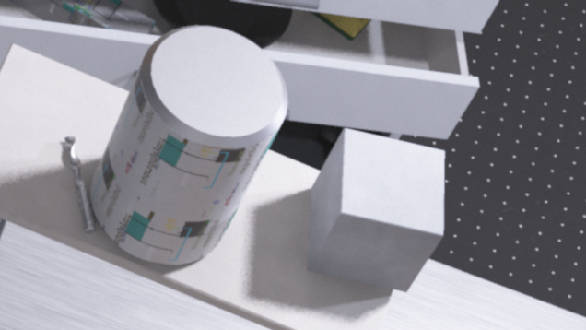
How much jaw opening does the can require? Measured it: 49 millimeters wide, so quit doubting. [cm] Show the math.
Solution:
Physical size = 4.9 cm (given)
There's nothing to calculate: the width is 4.9 cm.
